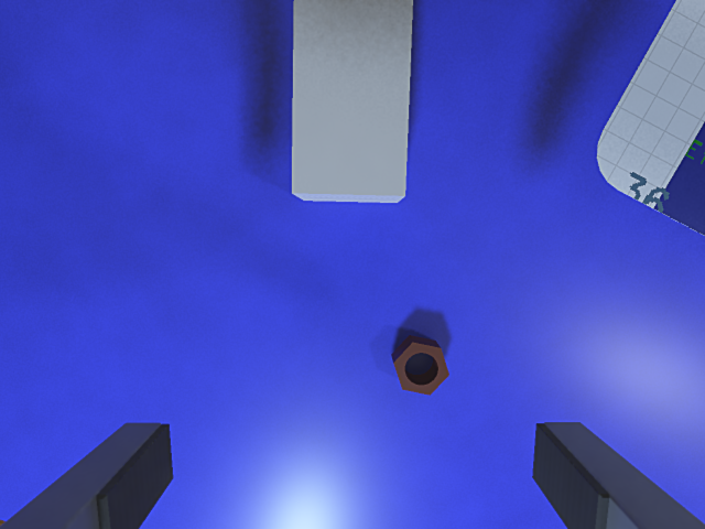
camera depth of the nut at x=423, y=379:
14.3cm
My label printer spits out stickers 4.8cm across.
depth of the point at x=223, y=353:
14.9cm
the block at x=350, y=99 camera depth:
11.4cm
